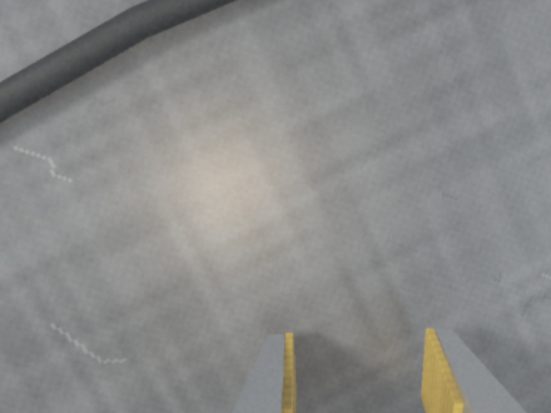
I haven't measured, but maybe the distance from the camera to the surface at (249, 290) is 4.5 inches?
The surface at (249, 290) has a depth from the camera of 4.4 inches.
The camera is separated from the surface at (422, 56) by 4.3 inches.
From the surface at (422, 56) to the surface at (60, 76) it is 2.8 inches.
